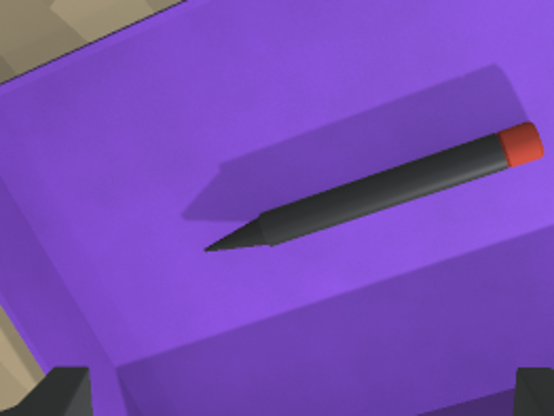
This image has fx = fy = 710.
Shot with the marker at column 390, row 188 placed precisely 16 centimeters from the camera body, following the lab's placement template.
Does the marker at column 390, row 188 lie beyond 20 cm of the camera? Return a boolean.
False

